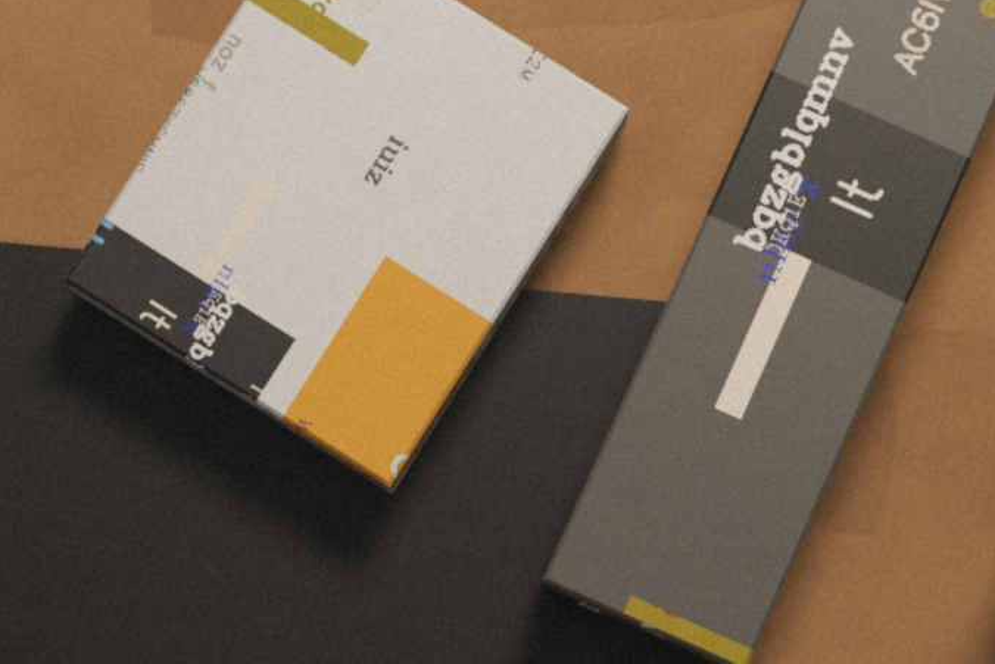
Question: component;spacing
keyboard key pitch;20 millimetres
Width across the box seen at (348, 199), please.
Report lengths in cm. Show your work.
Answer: Depth ≈ 84.7 cm
Edges: (184, 94), (513, 302)
Apparent size = √((513 − 184)² + (302 − 94)²) = 389 px
Focal length ≈ 4350 px
True size = depth × apparent size / focal length = 84.7 × 389 / 4350 = 7.6 cm
